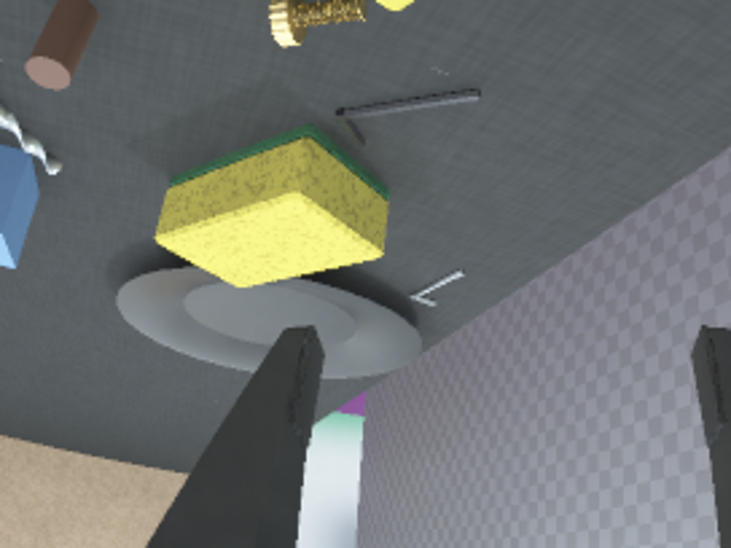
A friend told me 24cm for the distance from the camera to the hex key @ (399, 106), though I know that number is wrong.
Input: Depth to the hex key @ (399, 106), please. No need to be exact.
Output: About 27cm from the camera.
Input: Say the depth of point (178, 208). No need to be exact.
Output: Roughly 32cm from the viewpoint.
